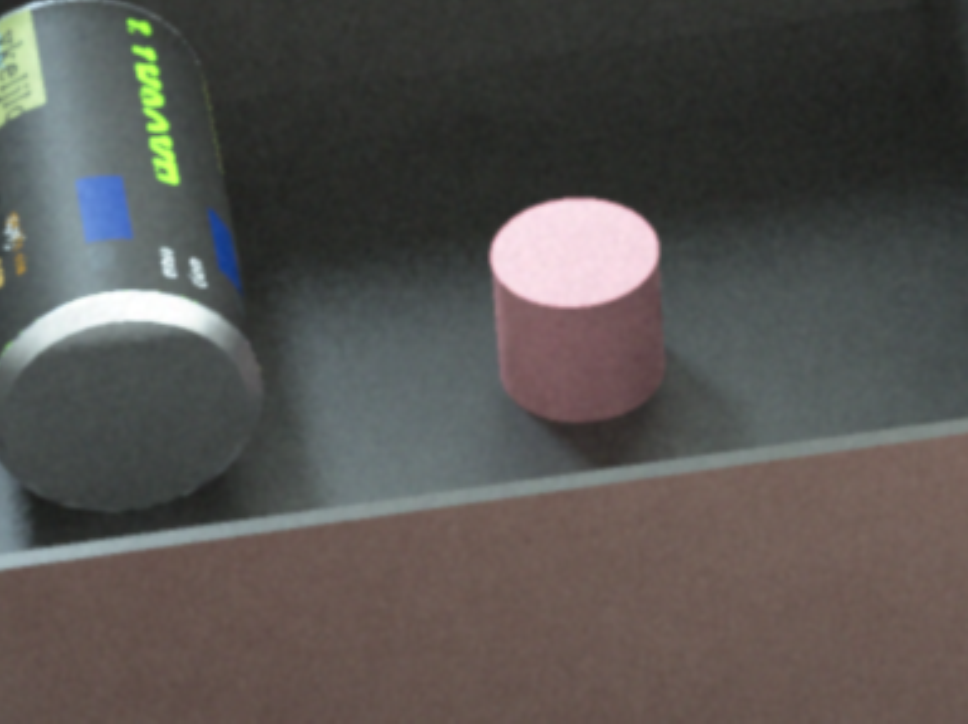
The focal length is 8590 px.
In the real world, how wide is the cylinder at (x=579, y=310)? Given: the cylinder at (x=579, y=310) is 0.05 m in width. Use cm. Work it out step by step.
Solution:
Real size: about 5.0 cm (as stated)
Answer: 5.0 cm
